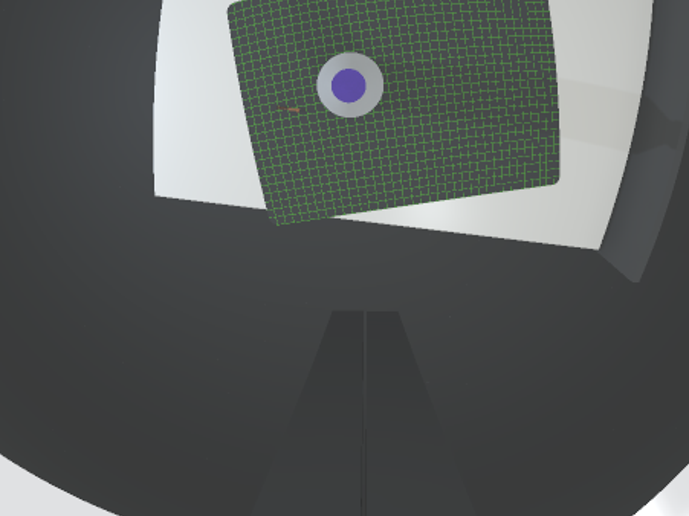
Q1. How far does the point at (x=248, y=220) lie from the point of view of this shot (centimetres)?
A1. The depth is 134 centimeters.

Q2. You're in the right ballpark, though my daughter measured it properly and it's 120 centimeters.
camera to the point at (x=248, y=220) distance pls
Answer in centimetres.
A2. From what you told me, 120 centimeters.

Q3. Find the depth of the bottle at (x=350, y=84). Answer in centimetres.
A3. 26 centimeters from the camera.

